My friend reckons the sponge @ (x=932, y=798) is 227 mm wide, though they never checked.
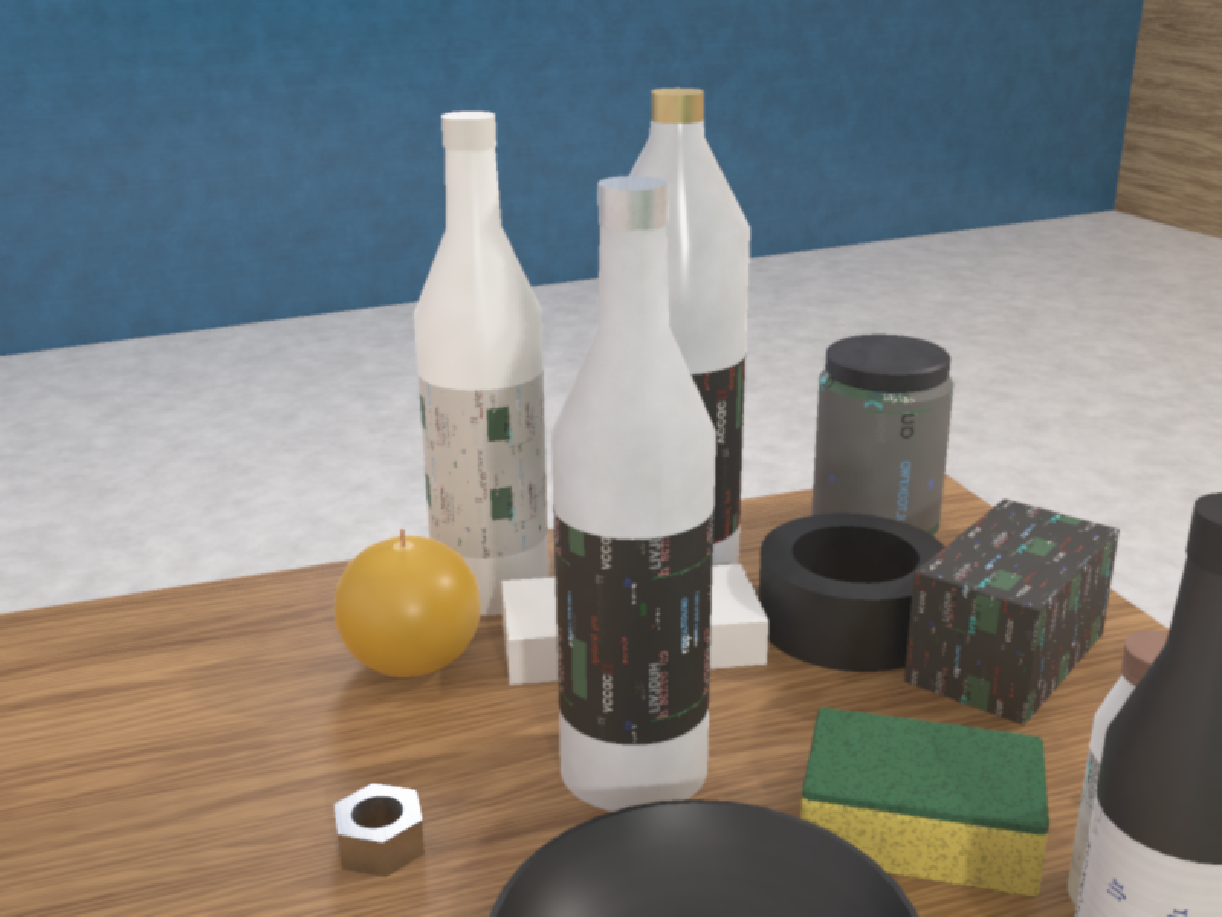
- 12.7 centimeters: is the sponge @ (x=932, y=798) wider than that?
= Nope.
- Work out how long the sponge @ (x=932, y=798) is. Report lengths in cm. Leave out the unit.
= 10.6
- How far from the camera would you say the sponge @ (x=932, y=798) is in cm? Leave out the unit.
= 59.1
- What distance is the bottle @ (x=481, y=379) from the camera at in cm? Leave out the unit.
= 76.6
